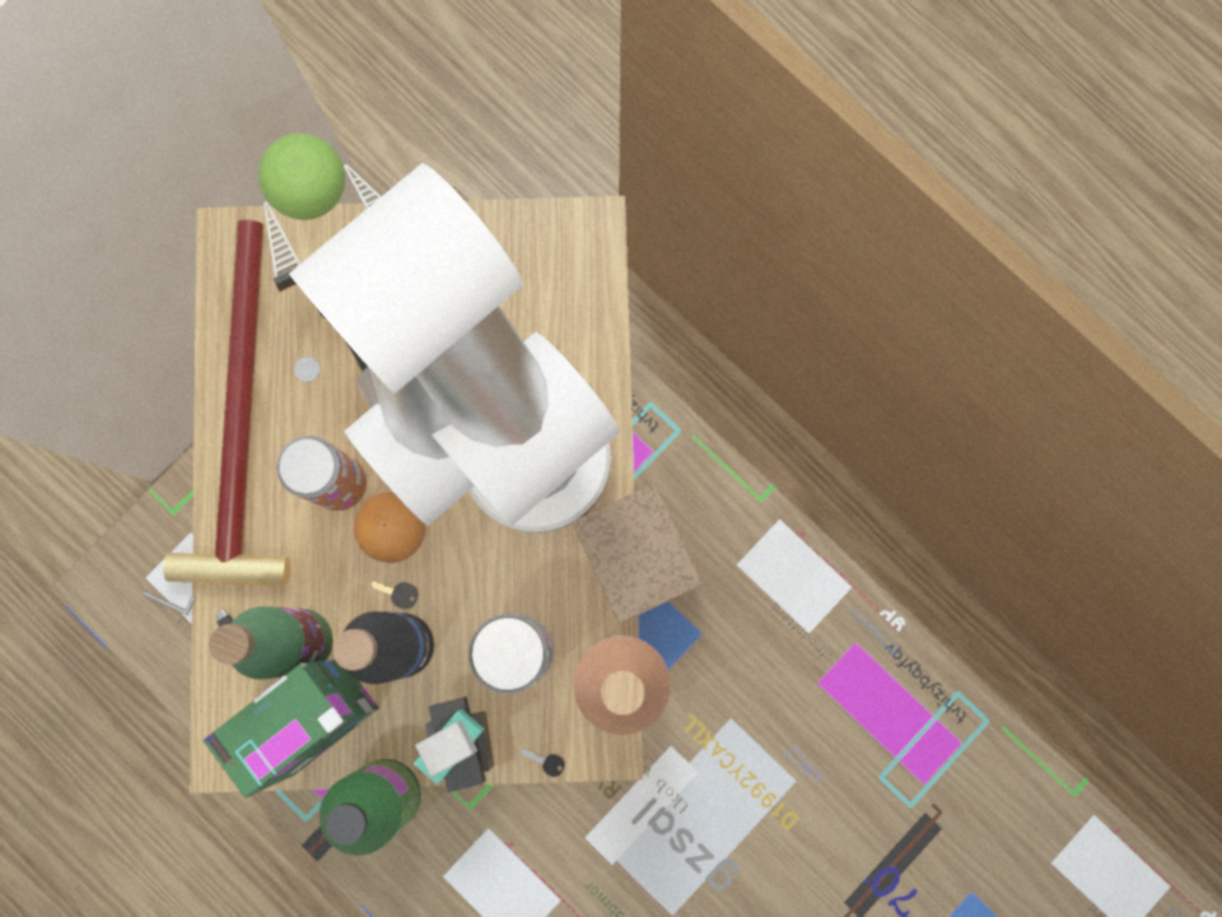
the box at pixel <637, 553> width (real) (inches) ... 3
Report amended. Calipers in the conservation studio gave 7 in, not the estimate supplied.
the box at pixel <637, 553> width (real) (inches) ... 7
